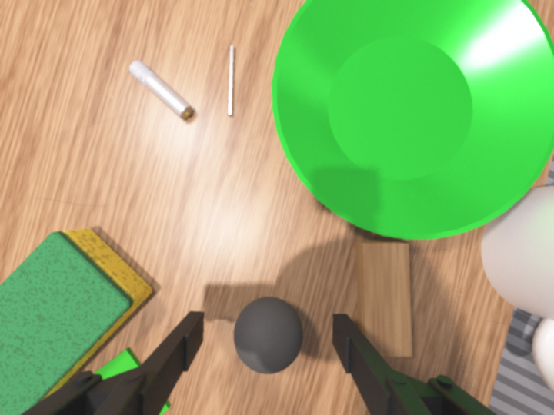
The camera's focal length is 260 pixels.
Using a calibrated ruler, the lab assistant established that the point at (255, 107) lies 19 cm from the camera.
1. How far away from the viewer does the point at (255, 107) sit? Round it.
19 cm
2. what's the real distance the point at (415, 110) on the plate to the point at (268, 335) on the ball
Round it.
18 cm
